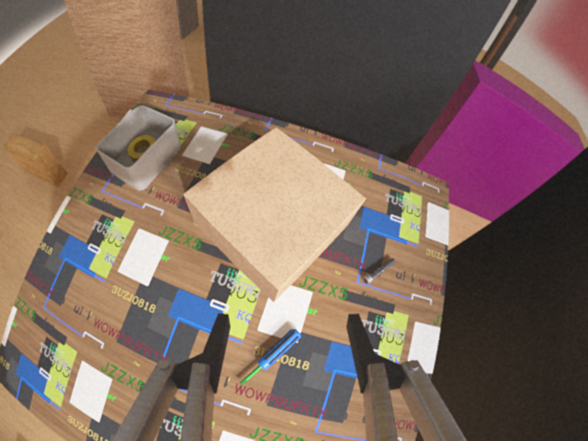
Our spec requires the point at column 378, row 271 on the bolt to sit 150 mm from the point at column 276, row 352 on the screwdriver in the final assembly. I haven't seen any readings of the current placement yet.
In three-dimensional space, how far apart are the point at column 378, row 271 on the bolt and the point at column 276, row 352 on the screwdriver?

Somewhere around 194 mm.

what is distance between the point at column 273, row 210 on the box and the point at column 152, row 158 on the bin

Somewhere around 234 mm.

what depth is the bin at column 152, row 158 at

It's 418 mm away.

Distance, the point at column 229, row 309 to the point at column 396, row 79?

About 680 mm, straight-line.

